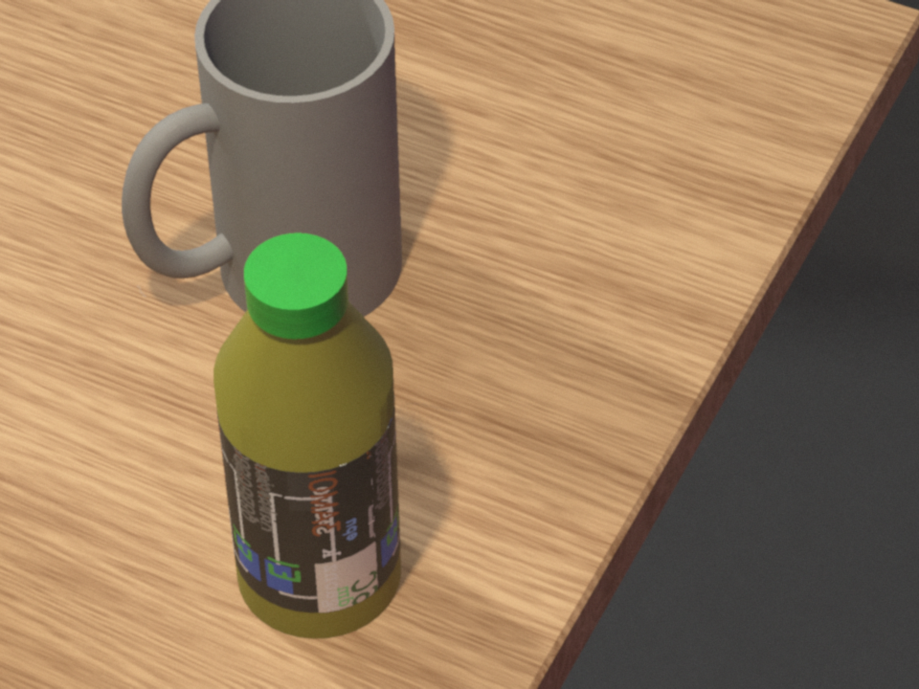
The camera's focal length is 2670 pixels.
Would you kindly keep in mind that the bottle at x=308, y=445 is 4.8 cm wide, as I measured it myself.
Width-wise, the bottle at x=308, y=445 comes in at 4.8 cm.
